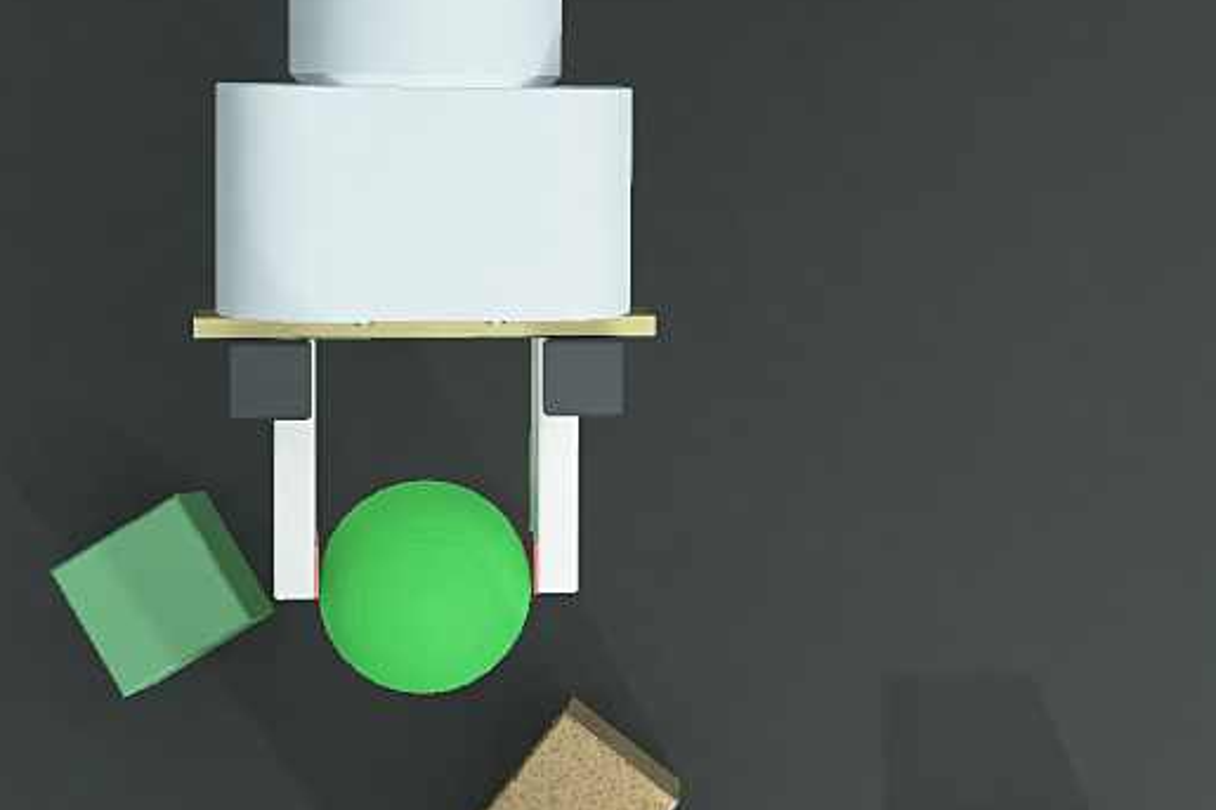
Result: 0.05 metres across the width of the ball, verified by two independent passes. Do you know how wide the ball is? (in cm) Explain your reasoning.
Actual size ~ 5.0 cm (as stated)
No estimate is needed, so the answer is 5.0 cm.
